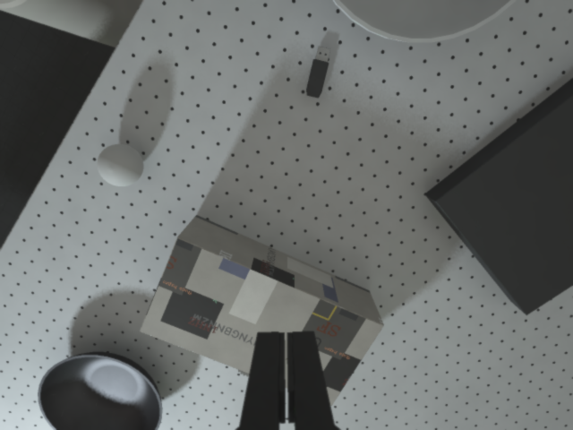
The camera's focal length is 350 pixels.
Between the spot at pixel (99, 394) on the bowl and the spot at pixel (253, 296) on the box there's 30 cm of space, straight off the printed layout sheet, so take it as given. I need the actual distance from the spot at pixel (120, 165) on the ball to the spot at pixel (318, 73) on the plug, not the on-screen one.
Straight line: 21.4 cm.
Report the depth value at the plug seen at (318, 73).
The depth is 34.4 cm.
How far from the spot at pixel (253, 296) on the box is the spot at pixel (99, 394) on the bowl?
Using the given value, 30 cm.
